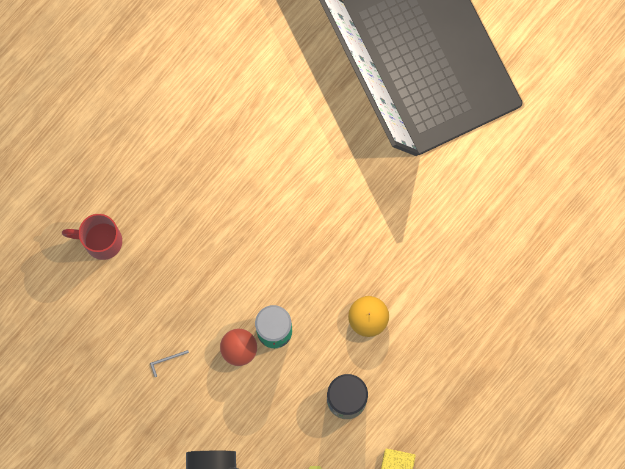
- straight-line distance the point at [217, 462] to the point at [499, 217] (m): 0.82
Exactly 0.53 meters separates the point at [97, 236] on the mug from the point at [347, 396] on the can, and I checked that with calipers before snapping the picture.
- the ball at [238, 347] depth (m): 3.32
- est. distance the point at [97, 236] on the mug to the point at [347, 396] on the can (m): 0.53
